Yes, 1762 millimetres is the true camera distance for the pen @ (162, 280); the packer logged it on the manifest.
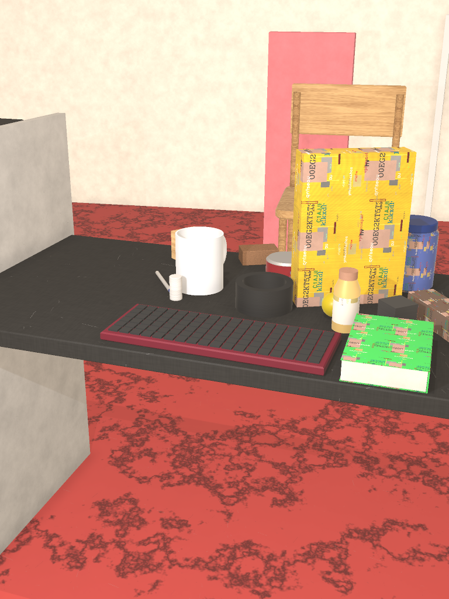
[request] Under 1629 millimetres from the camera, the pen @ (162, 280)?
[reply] no
